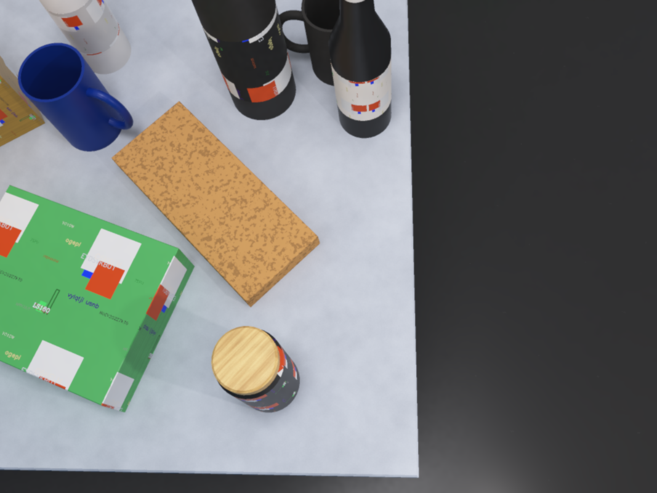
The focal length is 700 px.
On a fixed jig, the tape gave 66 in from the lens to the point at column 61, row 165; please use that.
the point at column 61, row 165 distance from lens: 66 in.
